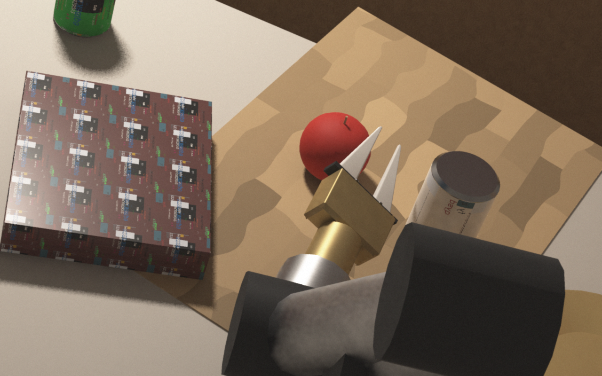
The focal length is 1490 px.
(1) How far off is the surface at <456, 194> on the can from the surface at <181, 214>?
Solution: My estimate is 27.6 cm.
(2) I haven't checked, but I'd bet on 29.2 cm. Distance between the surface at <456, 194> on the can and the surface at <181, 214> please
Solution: approx 27.6 cm
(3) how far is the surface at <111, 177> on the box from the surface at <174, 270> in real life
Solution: Roughly 11.6 cm.
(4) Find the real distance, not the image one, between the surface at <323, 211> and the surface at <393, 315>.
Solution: Around 43.4 cm, point to point.
